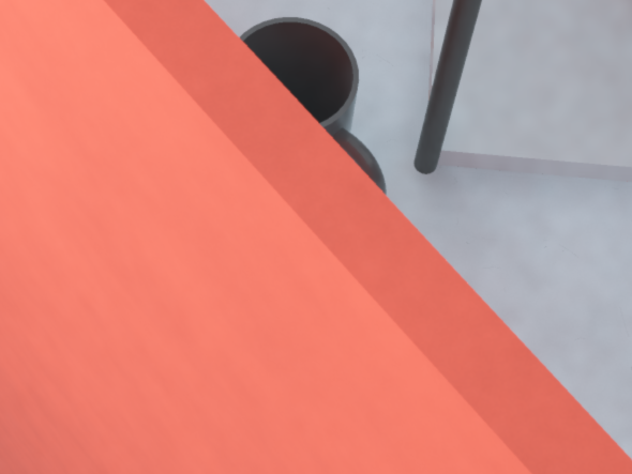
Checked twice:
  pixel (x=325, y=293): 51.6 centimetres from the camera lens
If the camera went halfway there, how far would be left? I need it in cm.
25.8 centimetres.
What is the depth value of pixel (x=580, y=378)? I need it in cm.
113.7 centimetres.
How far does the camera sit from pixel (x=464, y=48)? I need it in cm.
104.2 centimetres.
